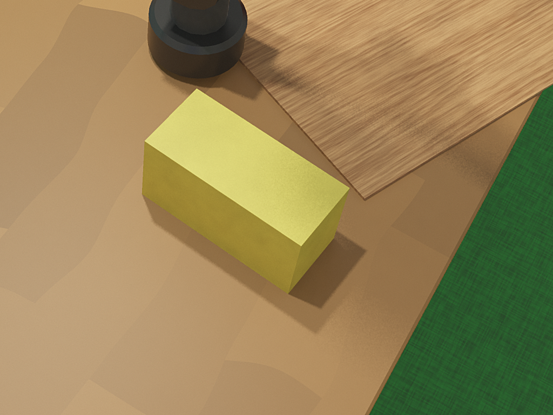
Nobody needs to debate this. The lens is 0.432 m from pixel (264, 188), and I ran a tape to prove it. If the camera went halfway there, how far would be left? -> It works out to 0.216 m.
